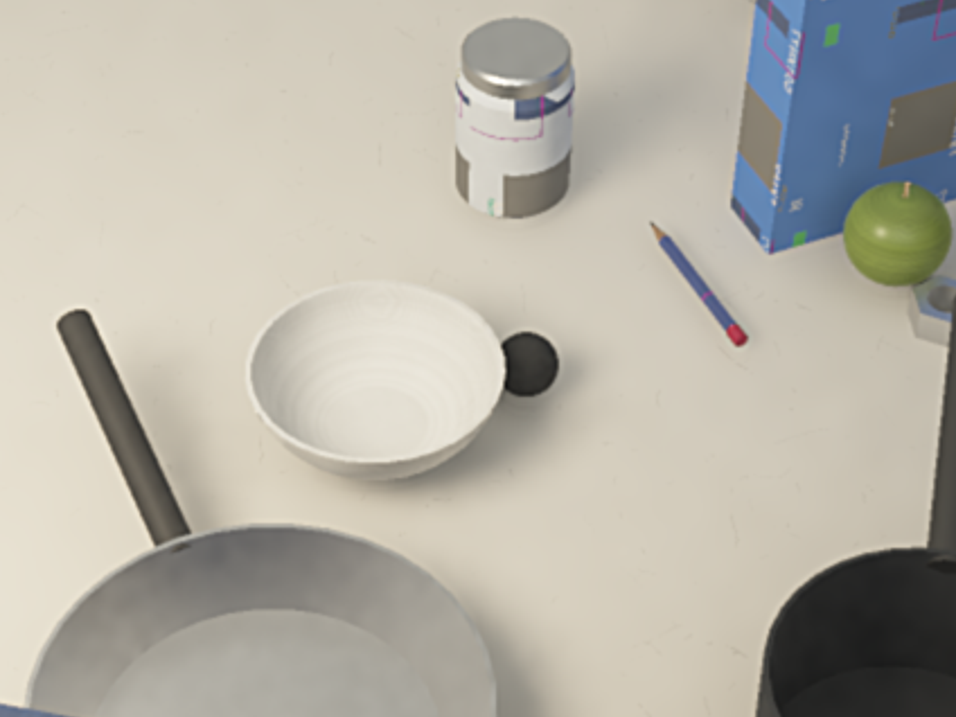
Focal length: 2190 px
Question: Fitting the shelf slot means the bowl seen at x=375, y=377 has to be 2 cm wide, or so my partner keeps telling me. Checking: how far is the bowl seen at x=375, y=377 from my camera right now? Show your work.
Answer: True span ~ 14.8 cm
Opposite edges: (246, 379), (501, 379)
Span in the image = 501 - 246 = 255 px
Depth = focal length * true span / span in the image = 2190 * 14.8 / 255 = 127.1 cm
